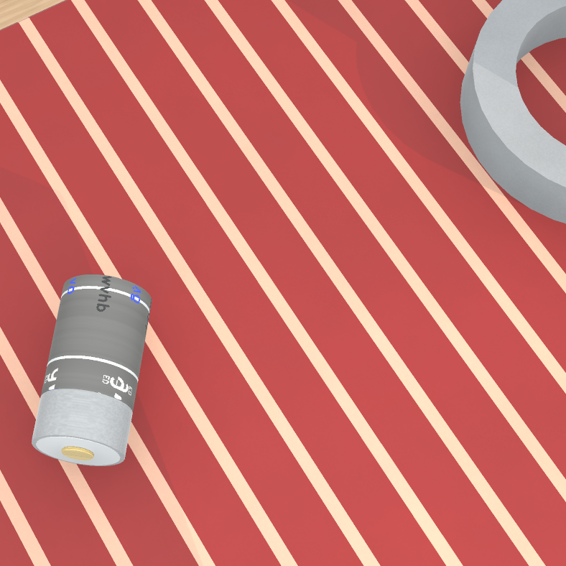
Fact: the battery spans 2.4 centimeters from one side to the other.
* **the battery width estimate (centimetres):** 2.4
